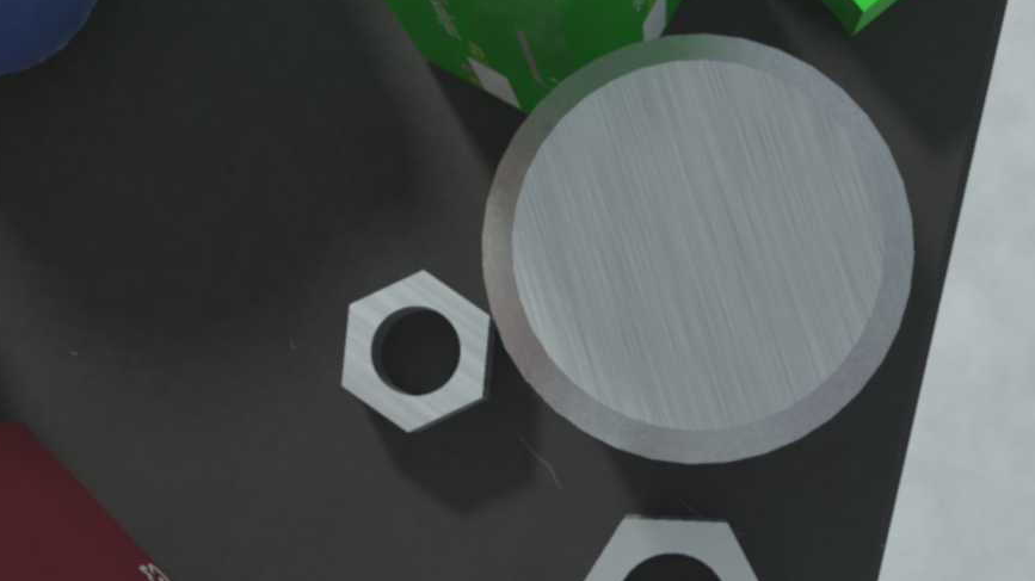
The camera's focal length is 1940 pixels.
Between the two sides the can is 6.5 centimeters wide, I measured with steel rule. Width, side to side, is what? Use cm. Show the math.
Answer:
True span = 6.5 cm, as given
Answer: 6.5 cm
